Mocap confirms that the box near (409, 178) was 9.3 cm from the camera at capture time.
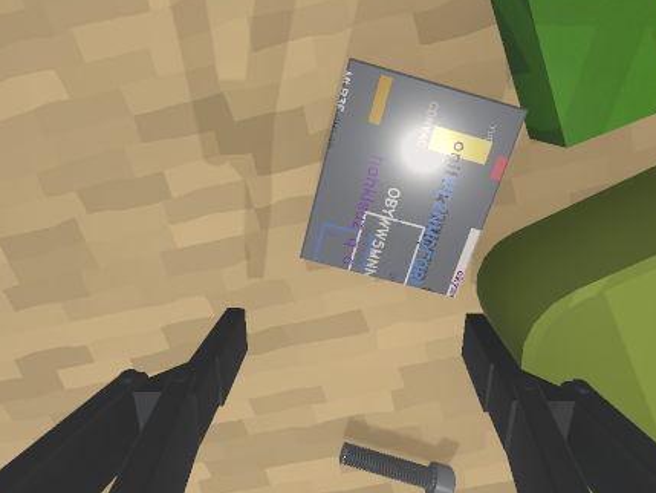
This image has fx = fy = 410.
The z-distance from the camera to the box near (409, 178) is 9.3 cm.
